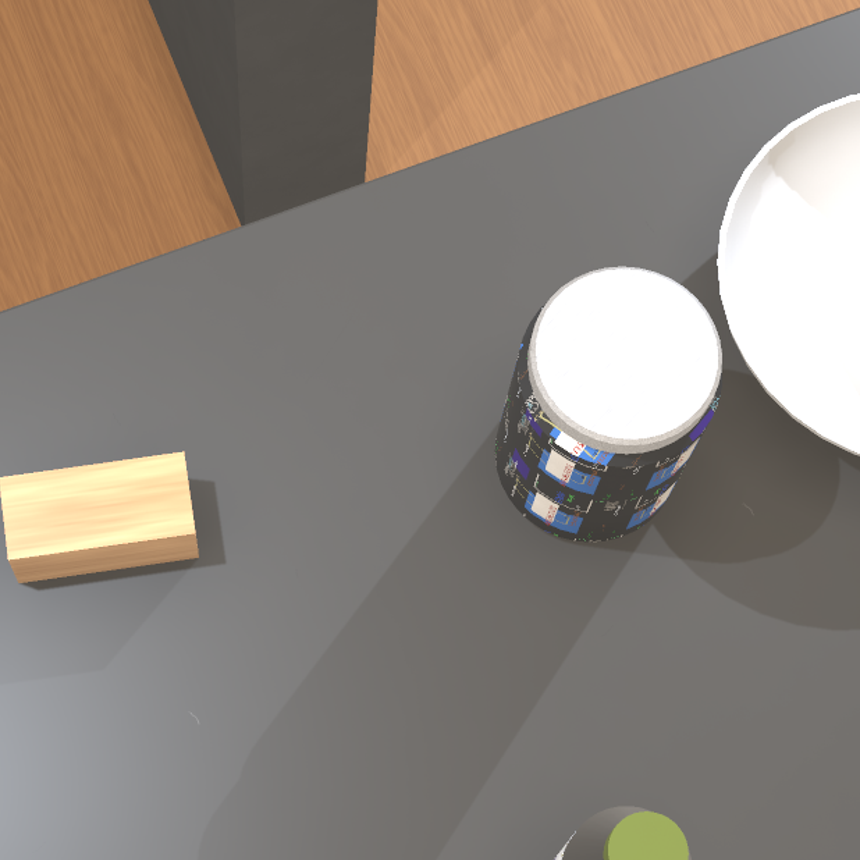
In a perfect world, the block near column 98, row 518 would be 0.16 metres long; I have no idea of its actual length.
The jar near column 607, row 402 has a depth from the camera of 0.906 metres.
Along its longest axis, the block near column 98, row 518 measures 0.084 metres.
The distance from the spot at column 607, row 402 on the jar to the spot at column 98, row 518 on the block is 0.238 metres.
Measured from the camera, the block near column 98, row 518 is 0.995 metres away.
